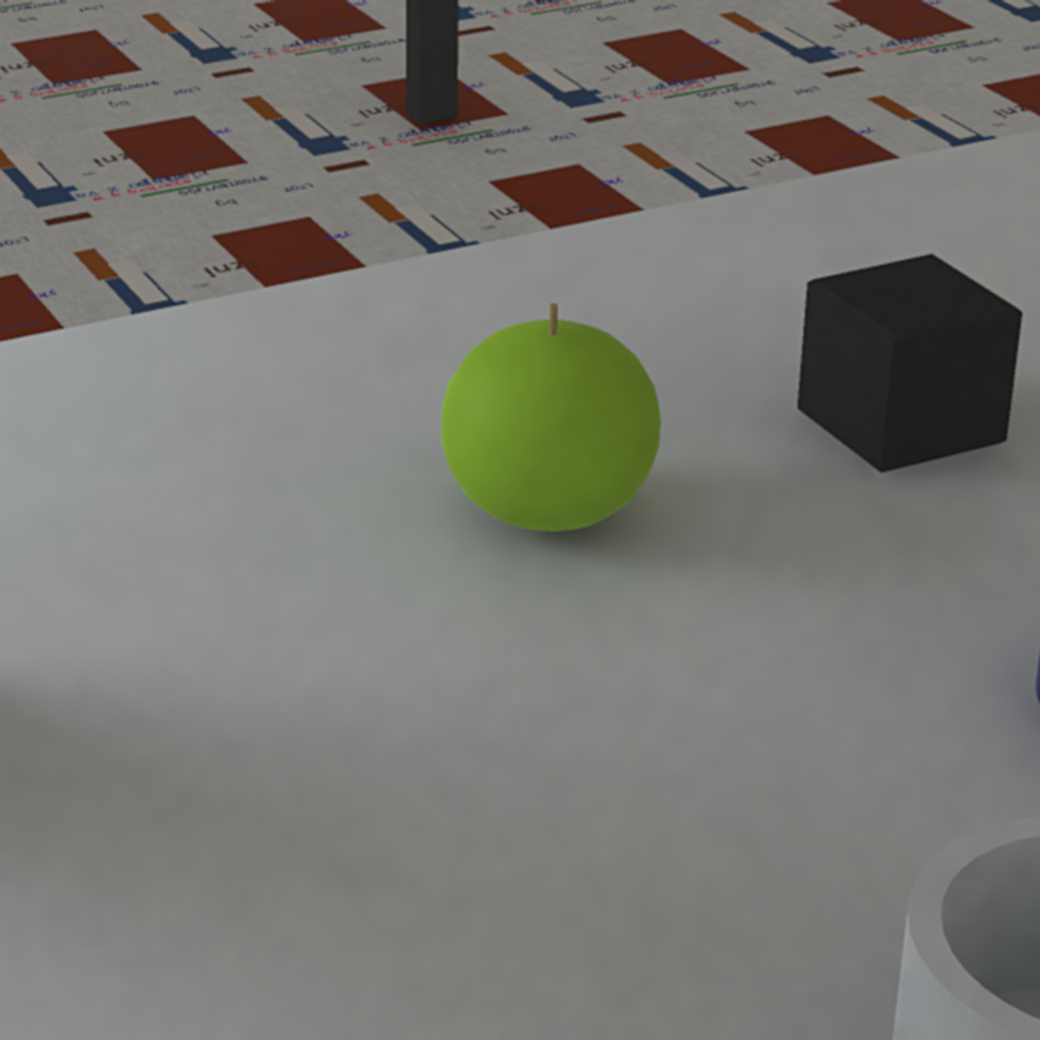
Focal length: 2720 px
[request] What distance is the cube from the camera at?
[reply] Its depth is about 89.7 centimeters.
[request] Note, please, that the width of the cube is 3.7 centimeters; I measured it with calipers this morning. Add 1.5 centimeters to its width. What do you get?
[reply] That would be 5.2 centimeters.
